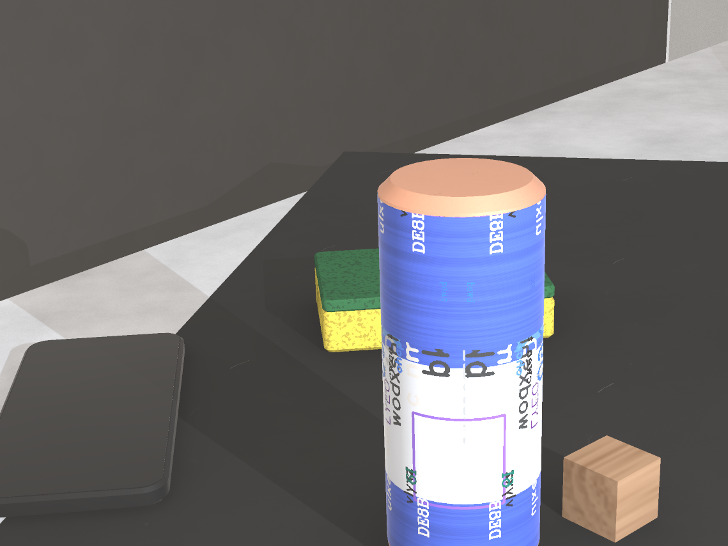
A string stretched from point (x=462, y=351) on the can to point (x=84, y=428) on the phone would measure 20 cm.
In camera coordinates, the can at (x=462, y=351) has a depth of 39.1 cm.
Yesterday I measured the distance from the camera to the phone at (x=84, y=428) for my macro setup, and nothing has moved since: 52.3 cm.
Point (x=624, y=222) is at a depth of 78.2 cm.
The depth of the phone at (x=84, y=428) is 52.3 cm.
